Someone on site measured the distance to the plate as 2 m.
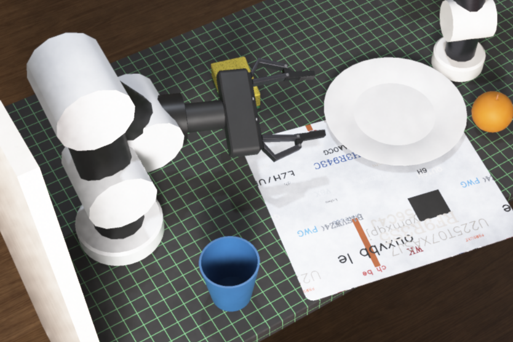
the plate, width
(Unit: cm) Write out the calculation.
Depth ≈ 200.0 cm (as stated)
Endpoints: (324, 111), (465, 111)
Size in the image = 465 - 324 = 141 px
Focal length ≈ 880 px
Actual size = depth · size in the image / focal length = 200.0 · 141 / 880 = 32.0 cm
